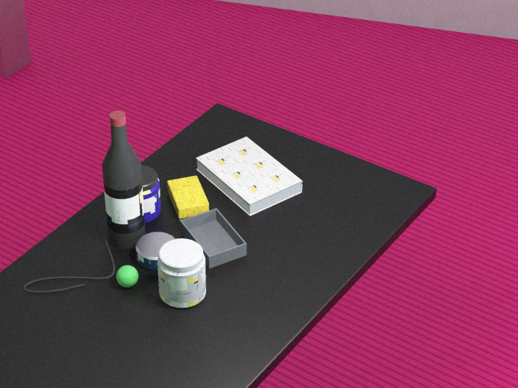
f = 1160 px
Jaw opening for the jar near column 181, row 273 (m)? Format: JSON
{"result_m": 0.09}
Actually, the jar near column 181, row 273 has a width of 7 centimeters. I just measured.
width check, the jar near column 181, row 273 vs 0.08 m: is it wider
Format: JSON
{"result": false}
